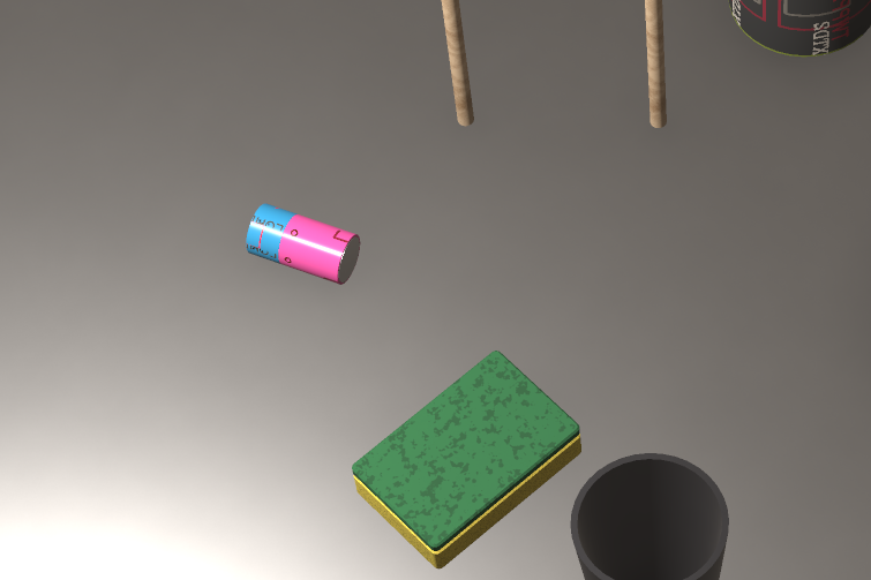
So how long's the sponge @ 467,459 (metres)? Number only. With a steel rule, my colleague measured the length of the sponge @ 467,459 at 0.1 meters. 0.1
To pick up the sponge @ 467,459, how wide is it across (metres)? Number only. 0.07
